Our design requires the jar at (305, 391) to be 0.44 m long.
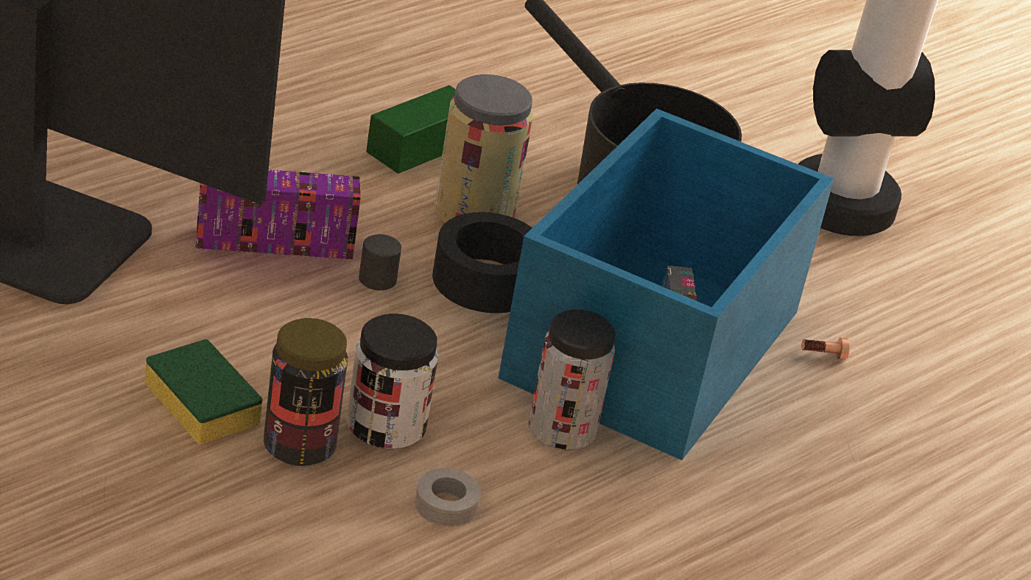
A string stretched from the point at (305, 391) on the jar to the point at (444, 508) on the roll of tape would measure 0.16 m.
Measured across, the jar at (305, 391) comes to 0.07 m.
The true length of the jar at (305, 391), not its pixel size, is 0.14 m.
